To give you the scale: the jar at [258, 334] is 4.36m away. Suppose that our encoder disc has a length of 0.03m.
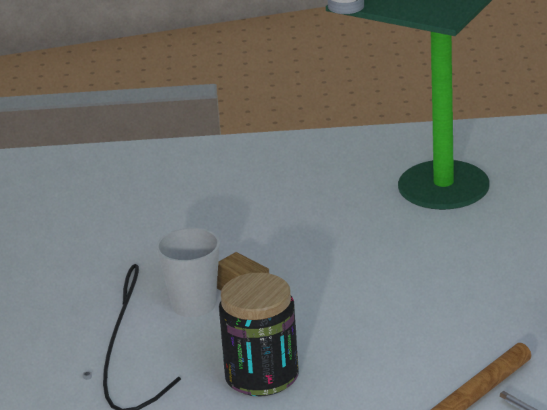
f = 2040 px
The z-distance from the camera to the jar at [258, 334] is 4.36m.
